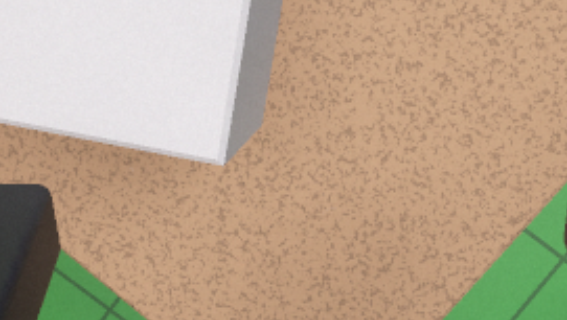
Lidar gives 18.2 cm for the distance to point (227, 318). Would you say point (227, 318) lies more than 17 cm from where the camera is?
yes
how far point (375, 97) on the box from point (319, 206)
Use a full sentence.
The segment joining point (375, 97) on the box and point (319, 206) has a length of 2.2 cm.
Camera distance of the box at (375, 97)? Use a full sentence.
Relative to the camera, the box at (375, 97) sits at a depth of 17 cm.
